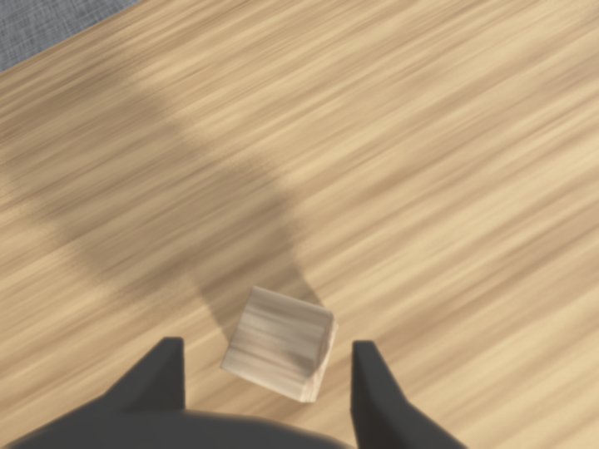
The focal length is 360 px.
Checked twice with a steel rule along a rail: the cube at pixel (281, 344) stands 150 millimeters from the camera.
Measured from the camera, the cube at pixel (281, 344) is 150 millimeters away.
